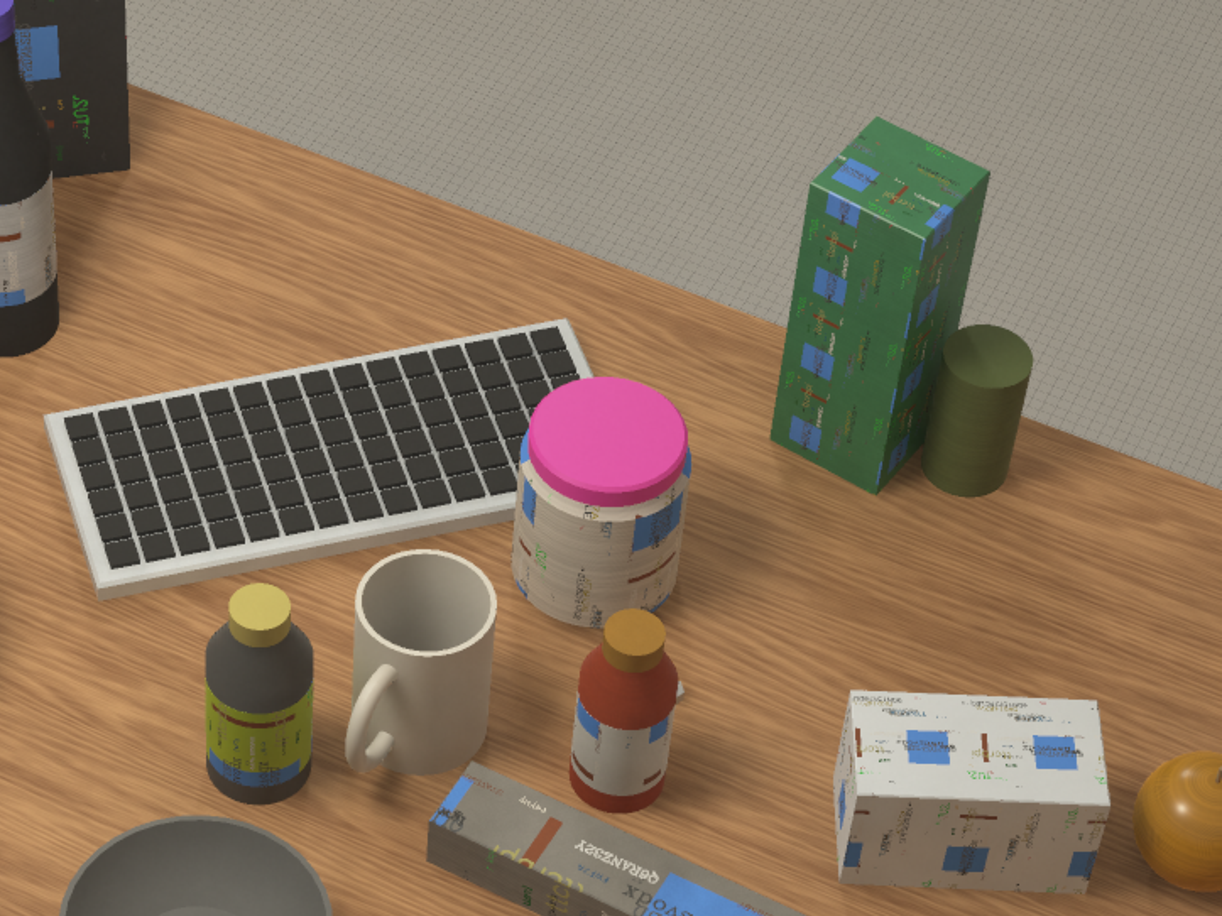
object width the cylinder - 5 centimetres
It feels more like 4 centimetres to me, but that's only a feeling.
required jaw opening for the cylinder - 5 centimetres
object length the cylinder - 10 centimetres
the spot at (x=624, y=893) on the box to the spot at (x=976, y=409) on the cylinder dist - 36 centimetres
